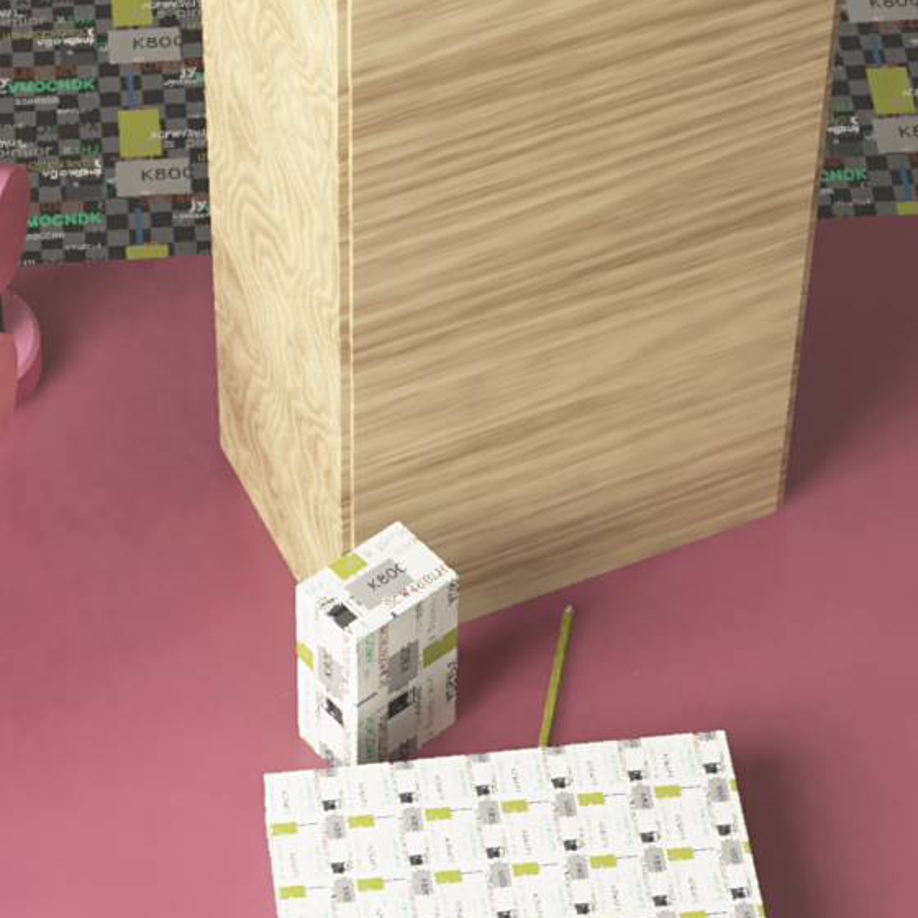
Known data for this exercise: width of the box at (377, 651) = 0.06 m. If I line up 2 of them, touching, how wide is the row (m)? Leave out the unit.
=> 0.12
